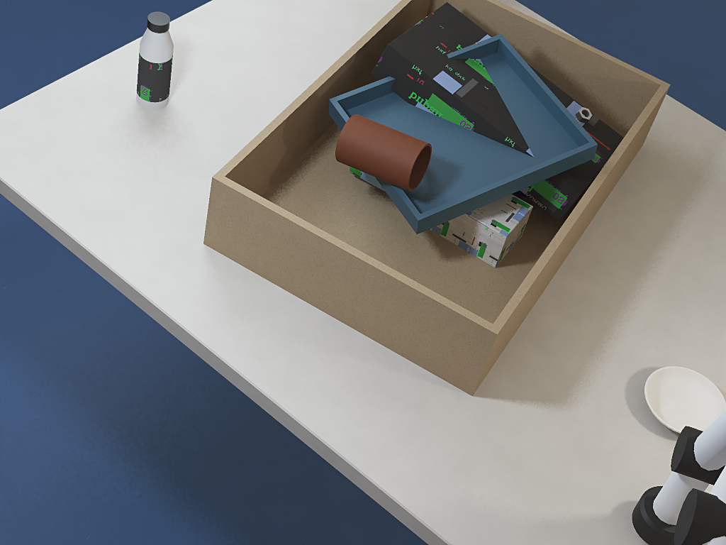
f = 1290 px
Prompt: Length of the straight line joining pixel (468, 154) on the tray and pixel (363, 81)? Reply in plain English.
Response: Straight line: 0.25 m.

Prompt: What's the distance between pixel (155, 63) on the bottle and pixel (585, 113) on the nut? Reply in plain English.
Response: ~0.61 m

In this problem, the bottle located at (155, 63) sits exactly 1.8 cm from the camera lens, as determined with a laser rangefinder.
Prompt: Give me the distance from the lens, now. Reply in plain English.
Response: It looks closer to 1.76 m, so I'd double-check that 1.8 cm.

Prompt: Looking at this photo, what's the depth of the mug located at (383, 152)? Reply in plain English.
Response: 1.63 m from the camera.

